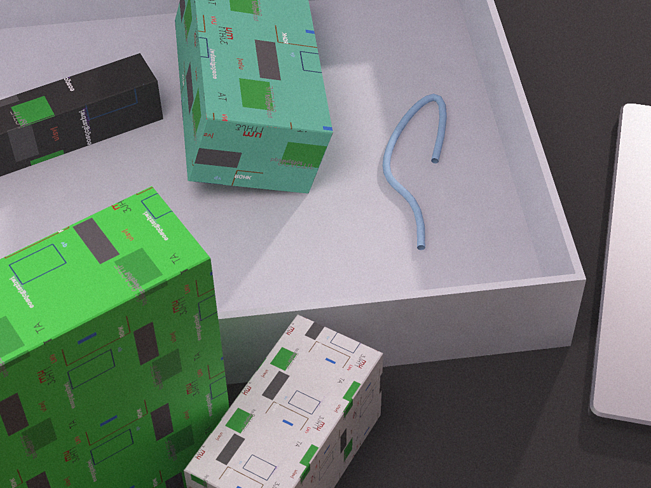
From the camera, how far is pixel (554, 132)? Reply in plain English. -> Roughly 103.2 cm from the viewpoint.
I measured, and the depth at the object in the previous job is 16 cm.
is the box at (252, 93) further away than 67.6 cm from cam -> yes
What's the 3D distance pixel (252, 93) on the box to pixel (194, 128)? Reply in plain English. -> Somewhere around 5.1 cm.
